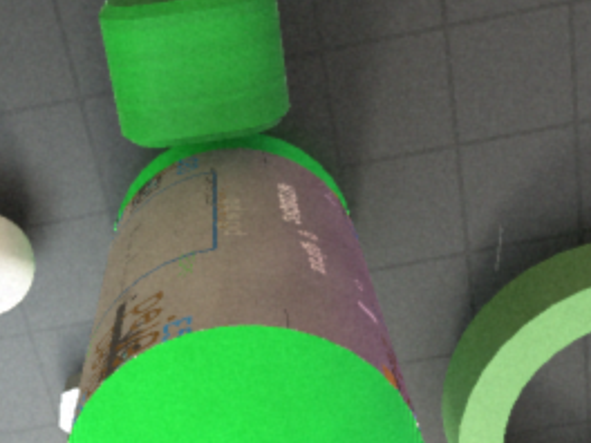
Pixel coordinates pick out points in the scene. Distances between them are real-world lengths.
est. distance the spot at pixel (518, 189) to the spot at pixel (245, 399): 158 mm
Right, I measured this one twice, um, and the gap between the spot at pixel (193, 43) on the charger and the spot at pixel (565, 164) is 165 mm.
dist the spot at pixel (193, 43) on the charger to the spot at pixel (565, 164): 165 mm
